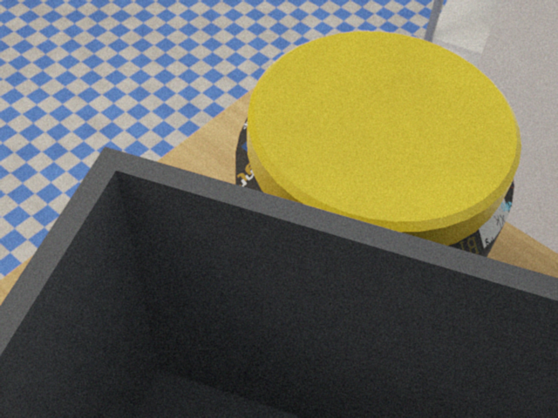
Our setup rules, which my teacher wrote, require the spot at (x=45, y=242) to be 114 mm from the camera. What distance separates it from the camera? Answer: About 158 mm.
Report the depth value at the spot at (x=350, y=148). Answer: About 200 mm.
